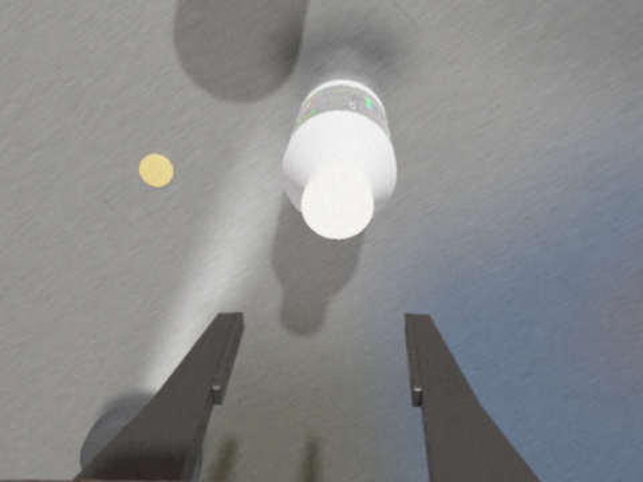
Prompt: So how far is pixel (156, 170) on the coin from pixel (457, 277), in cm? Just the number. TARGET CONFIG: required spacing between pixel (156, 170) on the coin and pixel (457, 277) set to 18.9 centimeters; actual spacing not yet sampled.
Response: 21.2

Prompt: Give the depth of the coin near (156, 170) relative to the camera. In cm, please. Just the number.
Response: 40.6

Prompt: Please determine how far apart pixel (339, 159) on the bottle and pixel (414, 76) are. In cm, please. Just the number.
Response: 12.9

